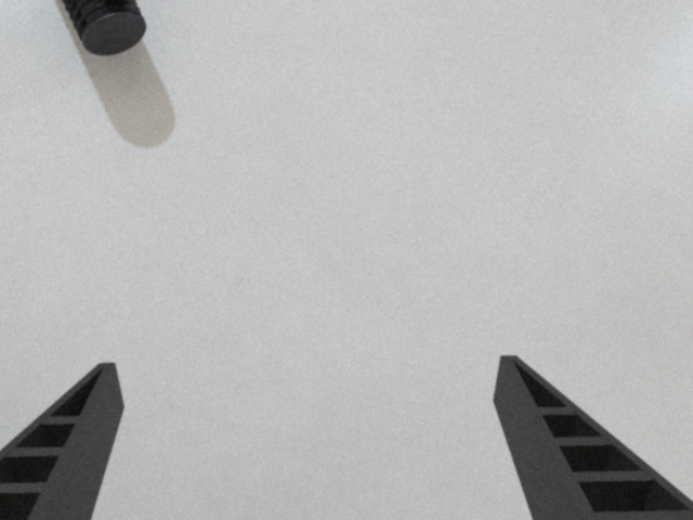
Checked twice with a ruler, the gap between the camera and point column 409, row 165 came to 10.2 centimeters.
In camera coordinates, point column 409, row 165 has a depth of 10.2 centimeters.
